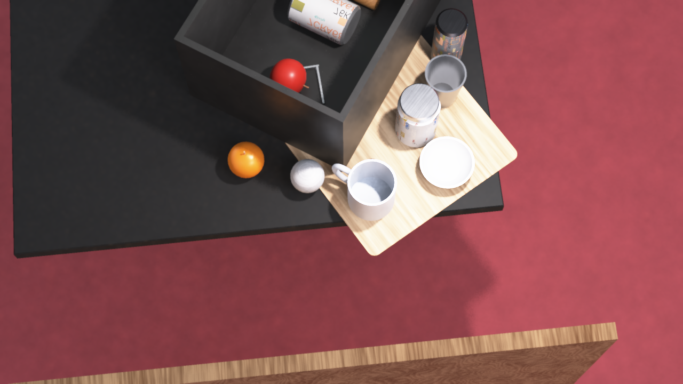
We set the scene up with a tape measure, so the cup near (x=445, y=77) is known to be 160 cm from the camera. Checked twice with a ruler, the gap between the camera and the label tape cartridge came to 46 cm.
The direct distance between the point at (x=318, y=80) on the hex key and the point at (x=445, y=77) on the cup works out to 17 cm.
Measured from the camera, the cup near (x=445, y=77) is 160 cm away.
